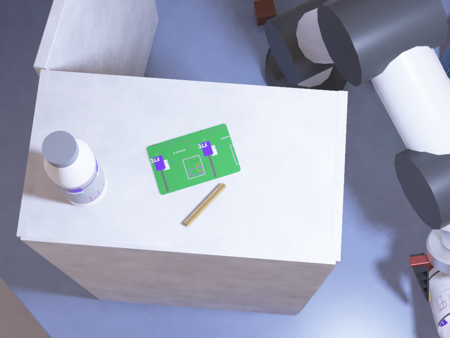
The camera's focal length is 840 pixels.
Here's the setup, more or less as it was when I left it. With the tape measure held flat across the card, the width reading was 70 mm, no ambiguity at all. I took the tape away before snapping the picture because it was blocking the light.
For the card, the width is 70 mm.
